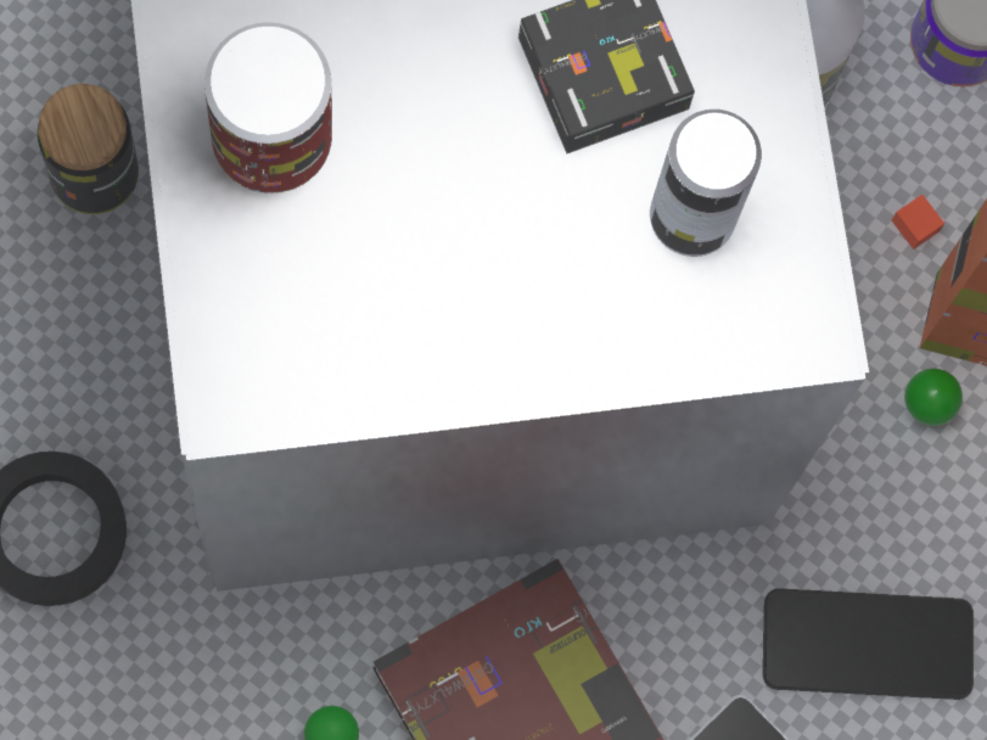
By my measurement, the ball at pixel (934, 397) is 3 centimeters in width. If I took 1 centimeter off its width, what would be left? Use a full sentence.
Going by the figure you gave, it's 2 centimeters.
